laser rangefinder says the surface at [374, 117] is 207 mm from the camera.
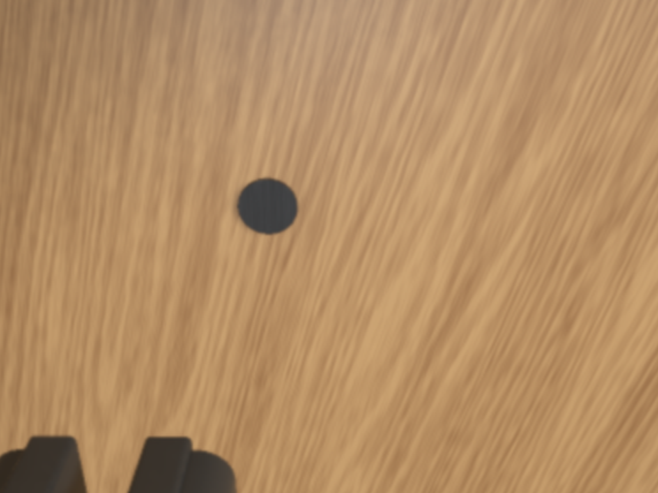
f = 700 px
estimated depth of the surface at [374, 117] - 207 mm
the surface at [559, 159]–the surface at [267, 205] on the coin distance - 91 mm
